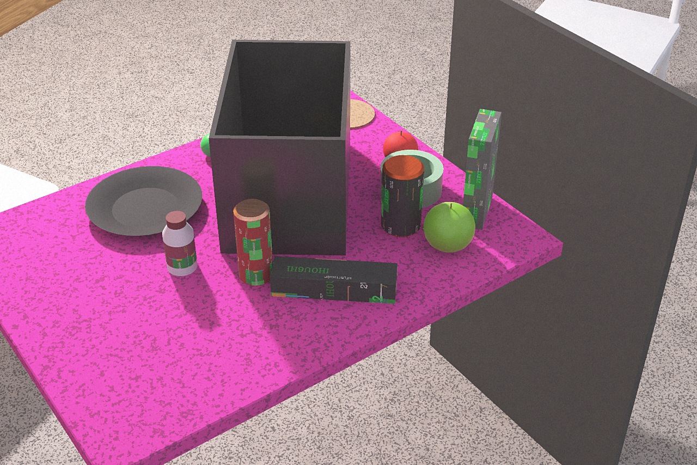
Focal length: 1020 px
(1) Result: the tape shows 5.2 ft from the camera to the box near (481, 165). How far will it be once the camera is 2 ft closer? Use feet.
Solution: 3.2 ft
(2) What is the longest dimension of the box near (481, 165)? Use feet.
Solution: about 0.6 ft
